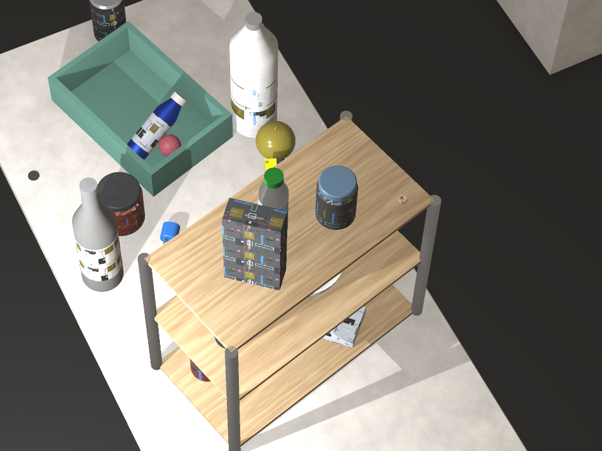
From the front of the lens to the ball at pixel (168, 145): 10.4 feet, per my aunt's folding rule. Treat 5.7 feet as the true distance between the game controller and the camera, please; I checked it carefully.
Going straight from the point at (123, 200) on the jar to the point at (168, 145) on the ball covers 0.6 feet.
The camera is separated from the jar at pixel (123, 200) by 10 feet.
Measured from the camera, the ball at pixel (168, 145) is 10.4 feet away.
